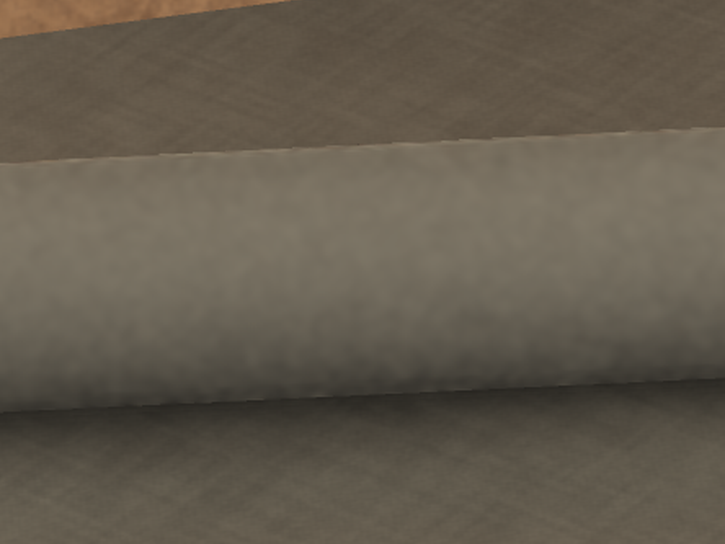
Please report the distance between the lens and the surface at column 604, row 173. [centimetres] 83.4 cm
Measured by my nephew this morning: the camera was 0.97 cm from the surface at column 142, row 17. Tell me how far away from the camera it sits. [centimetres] It looks closer to 91.5 cm, so I'd double-check that 0.97 cm.
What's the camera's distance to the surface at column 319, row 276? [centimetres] 83.3 cm
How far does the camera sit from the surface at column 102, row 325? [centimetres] 83.5 cm
